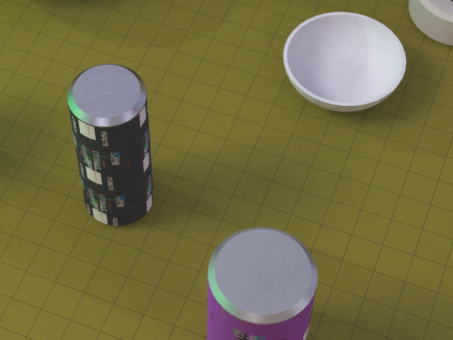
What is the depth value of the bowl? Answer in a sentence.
In camera coordinates, the bowl has a depth of 0.874 m.

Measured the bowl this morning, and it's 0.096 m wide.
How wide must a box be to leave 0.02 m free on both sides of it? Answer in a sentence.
That would be 0.136 m.

